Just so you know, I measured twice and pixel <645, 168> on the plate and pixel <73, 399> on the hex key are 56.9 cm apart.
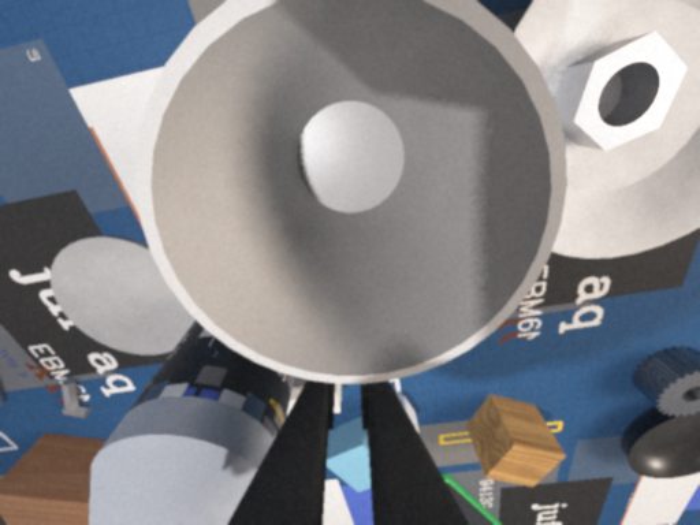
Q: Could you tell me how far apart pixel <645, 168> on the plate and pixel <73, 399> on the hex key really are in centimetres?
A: 56.9
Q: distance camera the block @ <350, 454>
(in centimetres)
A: 33
